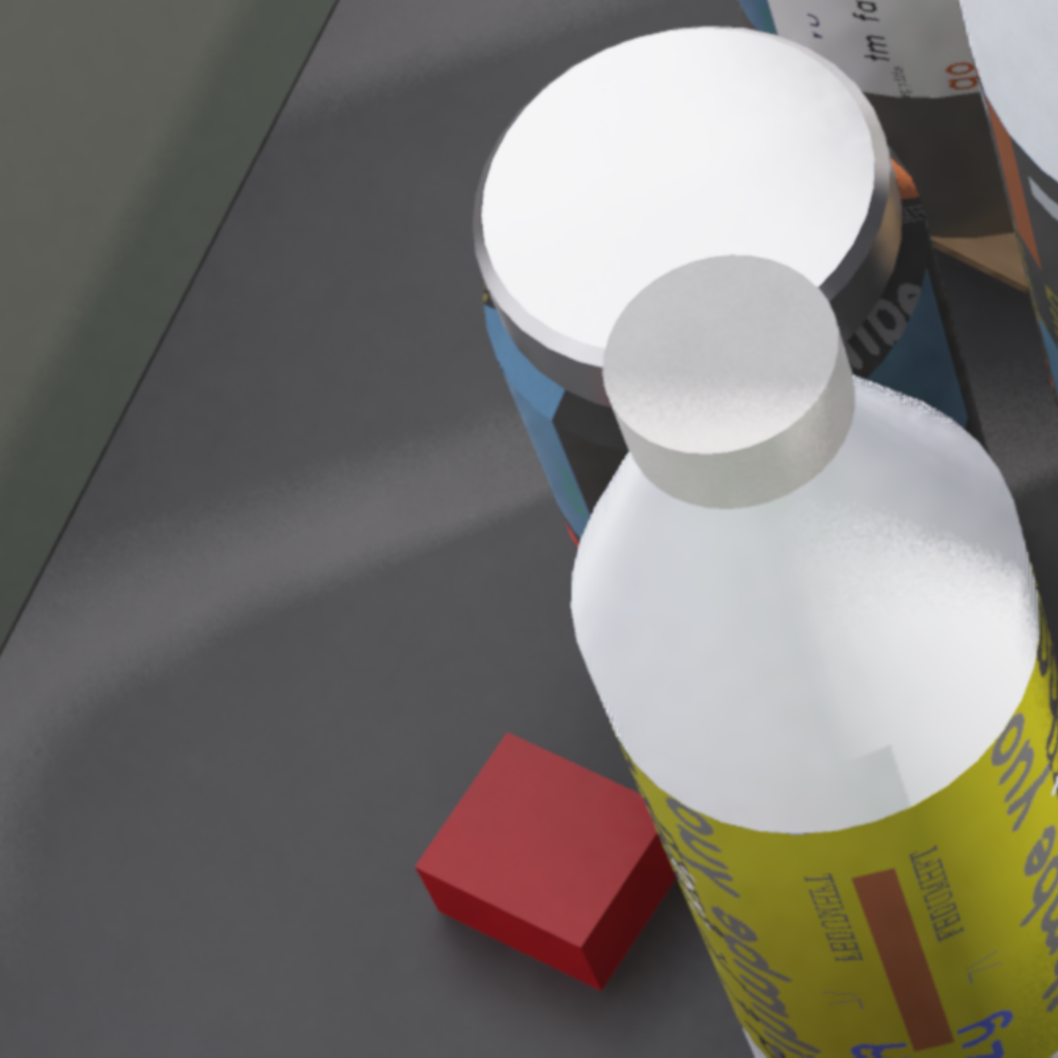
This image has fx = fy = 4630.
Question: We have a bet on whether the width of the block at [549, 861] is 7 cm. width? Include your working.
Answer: Distance ≈ 73.0 cm
Endpoints: (453, 810), (654, 909)
Size in the image = √((654 - 453)² + (909 - 810)²) = 224 px
Real size = distance · size in the image / focal length = 73.0 · 224 / 4630 = 3.5 cm
